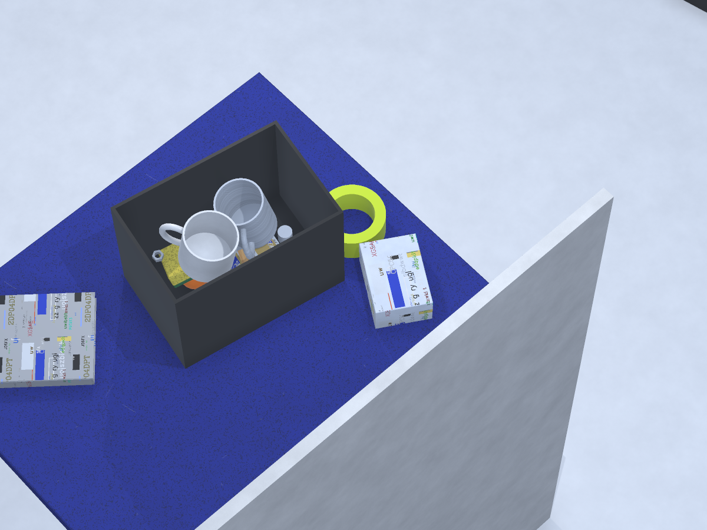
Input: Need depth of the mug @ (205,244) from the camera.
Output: 11 ft
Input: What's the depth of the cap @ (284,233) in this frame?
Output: 11.5 ft
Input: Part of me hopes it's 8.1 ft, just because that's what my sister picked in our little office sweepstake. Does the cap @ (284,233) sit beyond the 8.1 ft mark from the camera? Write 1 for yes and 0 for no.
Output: 1
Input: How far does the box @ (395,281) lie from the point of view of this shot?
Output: 11.3 ft
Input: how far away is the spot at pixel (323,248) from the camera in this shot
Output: 11 ft
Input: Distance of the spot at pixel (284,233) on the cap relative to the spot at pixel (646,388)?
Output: 3.2 ft
